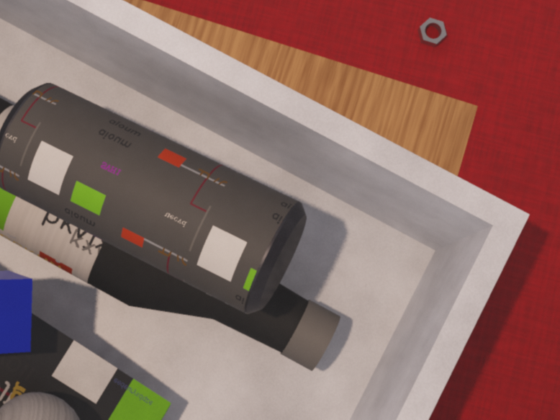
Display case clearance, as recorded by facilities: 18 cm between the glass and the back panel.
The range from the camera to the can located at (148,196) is 49.3 cm.
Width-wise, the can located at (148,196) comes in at 5.2 cm.
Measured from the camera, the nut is 63.2 cm away.
